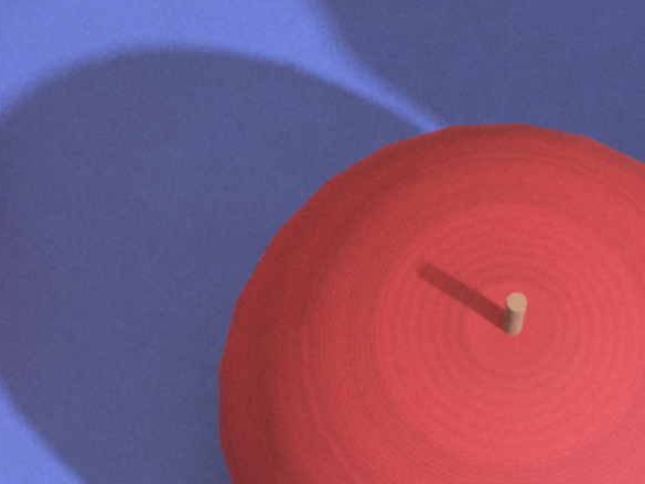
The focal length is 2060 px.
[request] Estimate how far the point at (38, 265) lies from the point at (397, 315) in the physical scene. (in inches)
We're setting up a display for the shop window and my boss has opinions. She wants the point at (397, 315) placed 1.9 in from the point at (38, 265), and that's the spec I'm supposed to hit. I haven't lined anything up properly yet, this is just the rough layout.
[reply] 4 in
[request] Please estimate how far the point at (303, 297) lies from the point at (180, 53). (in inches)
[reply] 3.8 in
